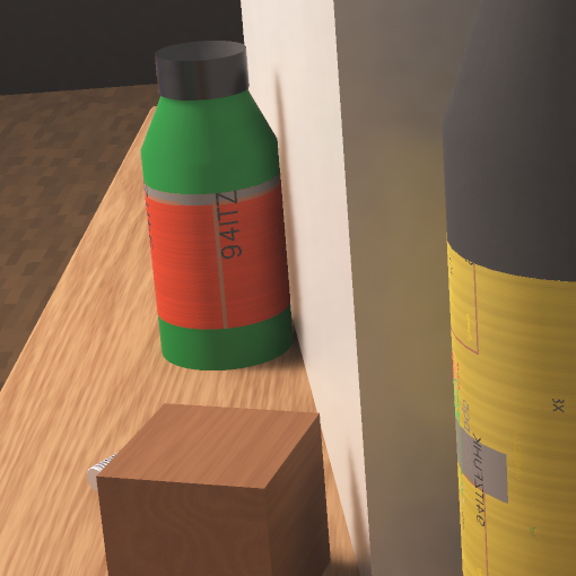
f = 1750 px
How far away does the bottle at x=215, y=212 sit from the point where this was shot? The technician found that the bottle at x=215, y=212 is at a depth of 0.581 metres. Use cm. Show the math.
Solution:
Distance ≈ 58.1 cm (from the question)
So the depth is 58.1 cm.
